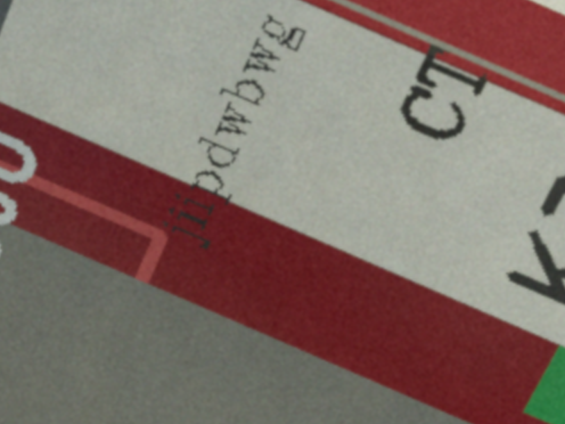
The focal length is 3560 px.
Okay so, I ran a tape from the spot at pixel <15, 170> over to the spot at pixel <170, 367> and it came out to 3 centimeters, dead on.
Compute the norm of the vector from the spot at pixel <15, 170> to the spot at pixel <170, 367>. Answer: It's 3 centimeters.
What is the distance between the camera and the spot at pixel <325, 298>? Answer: The camera is 39.4 centimeters from the spot at pixel <325, 298>.
